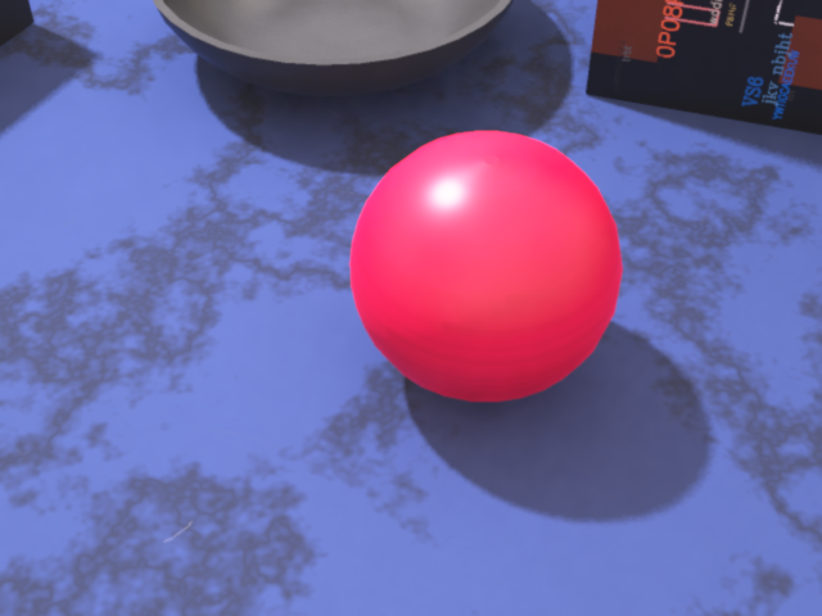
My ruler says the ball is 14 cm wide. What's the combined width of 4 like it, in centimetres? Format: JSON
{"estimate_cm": 56}

